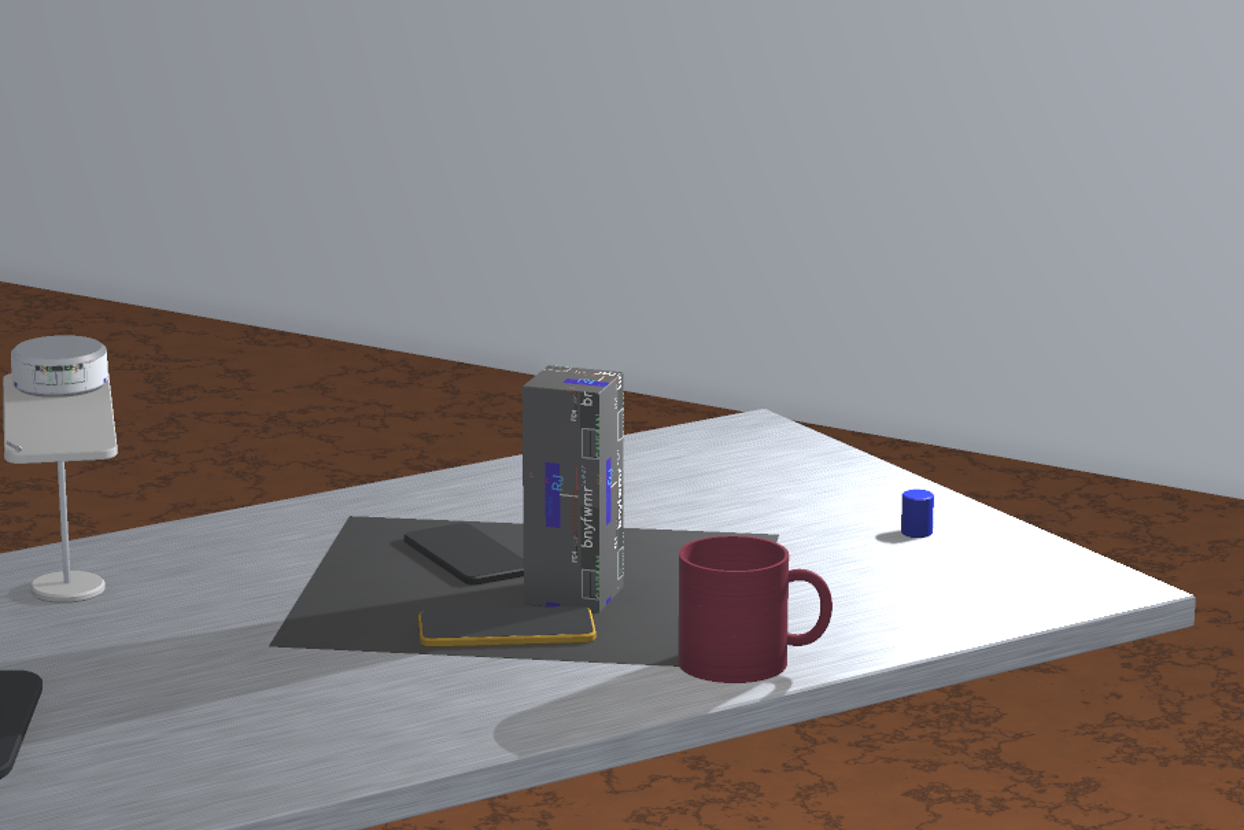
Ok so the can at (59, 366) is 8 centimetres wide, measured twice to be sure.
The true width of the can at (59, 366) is 8 centimetres.
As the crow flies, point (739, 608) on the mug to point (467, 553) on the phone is 37 centimetres.
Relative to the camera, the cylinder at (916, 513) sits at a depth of 311 centimetres.
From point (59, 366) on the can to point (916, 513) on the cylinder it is 76 centimetres.
